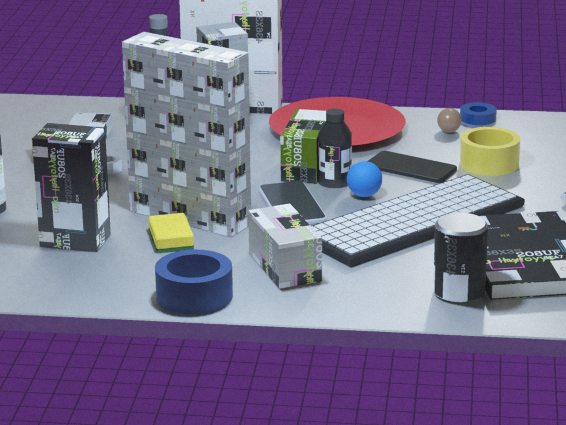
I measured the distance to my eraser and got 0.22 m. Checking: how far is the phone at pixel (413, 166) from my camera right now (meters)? 2.92 m
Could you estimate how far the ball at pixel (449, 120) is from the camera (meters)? 3.06 m
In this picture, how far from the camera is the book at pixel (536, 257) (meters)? 2.56 m
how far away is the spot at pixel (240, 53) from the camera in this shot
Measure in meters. 2.61 m
